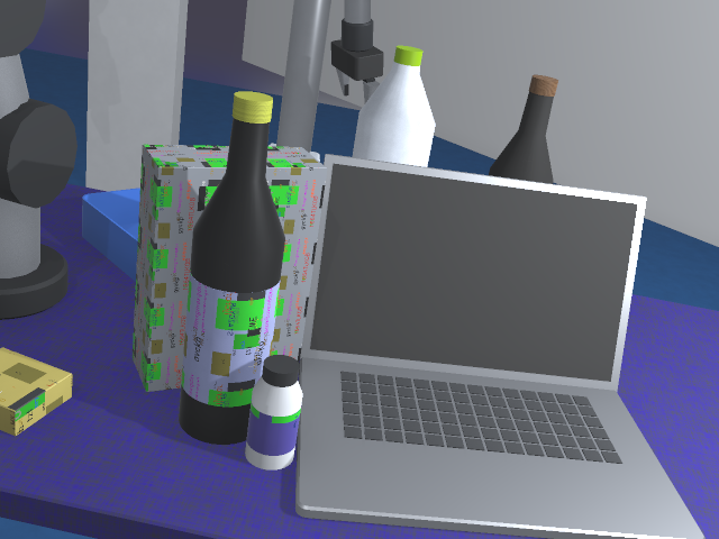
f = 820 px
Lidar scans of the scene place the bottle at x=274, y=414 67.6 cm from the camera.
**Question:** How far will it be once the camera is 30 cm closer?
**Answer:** 37.6 cm

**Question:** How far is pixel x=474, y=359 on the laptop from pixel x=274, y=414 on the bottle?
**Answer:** Approx. 27.5 cm

